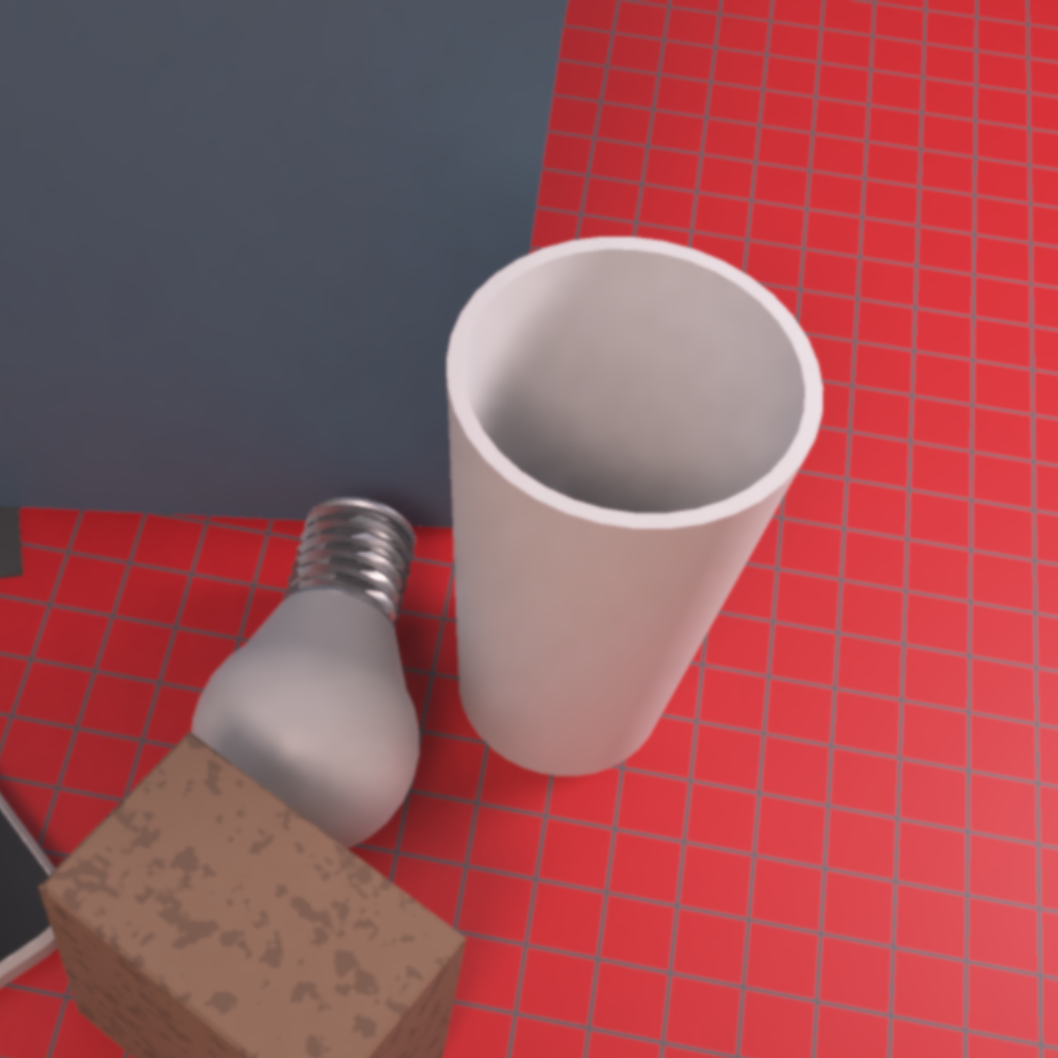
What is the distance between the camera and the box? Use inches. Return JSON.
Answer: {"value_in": 11.9}
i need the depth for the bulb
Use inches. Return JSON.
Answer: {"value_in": 13.9}
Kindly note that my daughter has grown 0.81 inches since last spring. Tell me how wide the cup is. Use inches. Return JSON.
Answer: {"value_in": 2.4}
